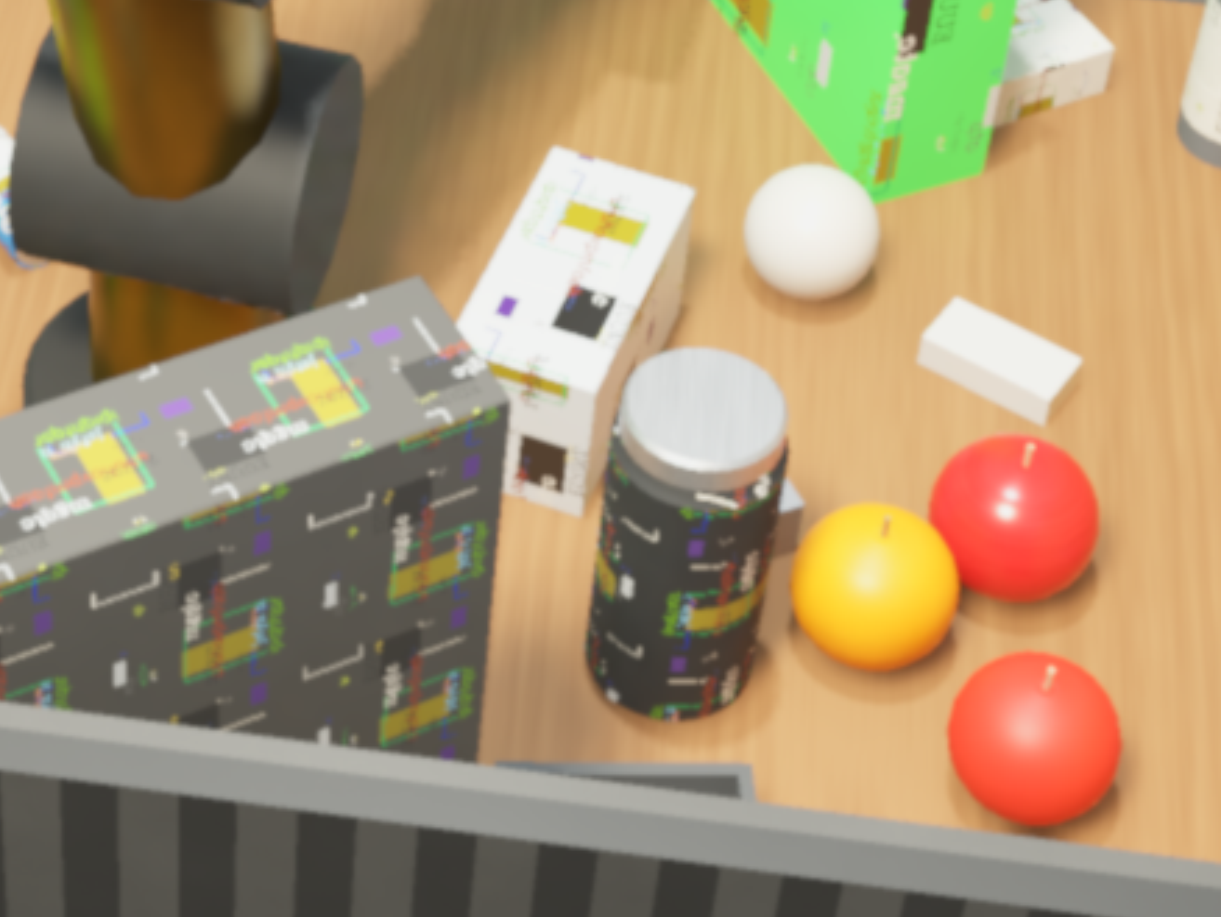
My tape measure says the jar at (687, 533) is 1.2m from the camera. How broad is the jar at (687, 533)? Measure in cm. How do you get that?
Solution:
Distance from the camera = 120.0 cm (given)
Edges: (600, 522), (774, 547)
Size in the image = √((774 - 600)² + (547 - 522)²) = 176 px
Focal length ≈ 3460 px
True size = distance from the camera × size in the image / focal length = 120.0 × 176 / 3460 = 6.1 cm
